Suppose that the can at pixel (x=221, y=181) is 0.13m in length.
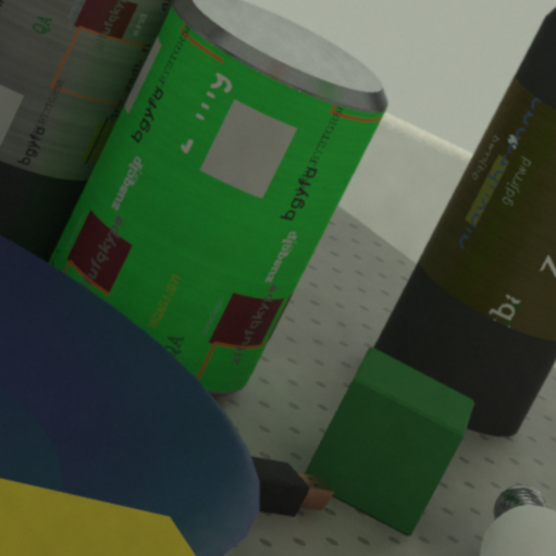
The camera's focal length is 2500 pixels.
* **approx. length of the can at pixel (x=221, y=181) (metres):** 0.13
